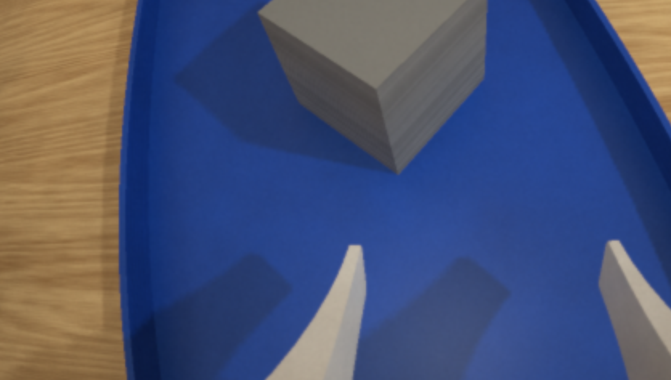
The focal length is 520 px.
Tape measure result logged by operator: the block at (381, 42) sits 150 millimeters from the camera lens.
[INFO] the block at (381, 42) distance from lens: 150 millimeters
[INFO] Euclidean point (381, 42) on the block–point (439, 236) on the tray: 71 millimeters
